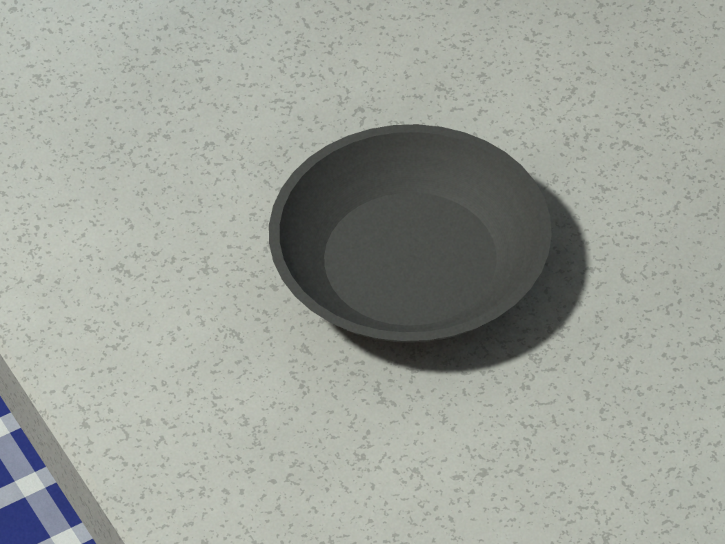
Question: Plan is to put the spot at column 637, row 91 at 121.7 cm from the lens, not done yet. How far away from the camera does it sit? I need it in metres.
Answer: Somewhere near 0.988 meters.

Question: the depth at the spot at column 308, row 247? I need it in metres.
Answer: I'd say 0.943 meters.

